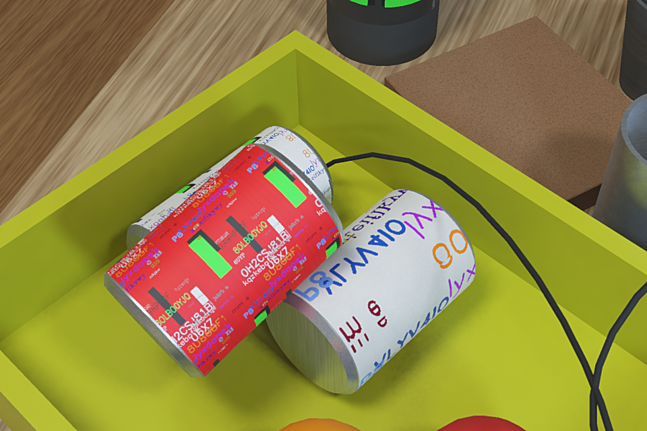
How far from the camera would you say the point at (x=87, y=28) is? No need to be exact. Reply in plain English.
Around 216 centimetres.
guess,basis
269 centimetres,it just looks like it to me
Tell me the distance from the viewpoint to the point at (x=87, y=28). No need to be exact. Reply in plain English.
216 centimetres or so.
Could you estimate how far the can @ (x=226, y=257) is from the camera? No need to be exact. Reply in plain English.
It's 48 centimetres away.
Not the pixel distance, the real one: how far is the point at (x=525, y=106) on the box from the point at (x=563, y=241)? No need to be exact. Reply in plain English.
Straight line: 15 centimetres.
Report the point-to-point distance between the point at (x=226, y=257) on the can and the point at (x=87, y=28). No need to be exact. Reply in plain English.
The distance is about 180 centimetres.
